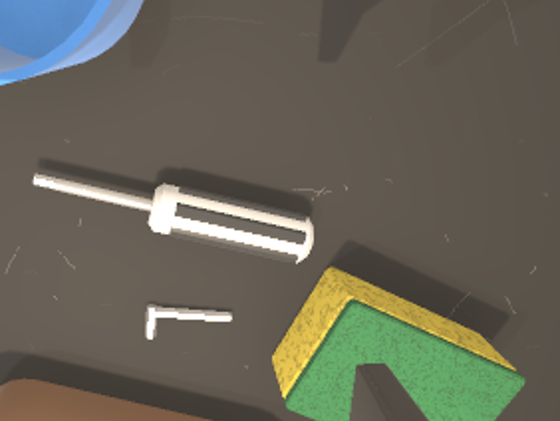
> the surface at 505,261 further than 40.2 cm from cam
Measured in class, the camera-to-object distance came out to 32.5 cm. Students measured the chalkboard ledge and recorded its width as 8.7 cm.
no
